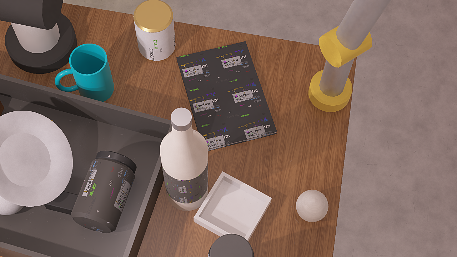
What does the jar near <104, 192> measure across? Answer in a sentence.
The width of the jar near <104, 192> is 3.1 inches.

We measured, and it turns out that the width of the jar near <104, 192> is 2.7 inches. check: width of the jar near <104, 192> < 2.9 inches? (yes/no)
yes

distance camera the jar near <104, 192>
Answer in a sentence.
Seen from the camera, the jar near <104, 192> lies at a depth of 40.7 inches.

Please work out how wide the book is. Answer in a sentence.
The span of the book from edge to edge is 4.9 inches.

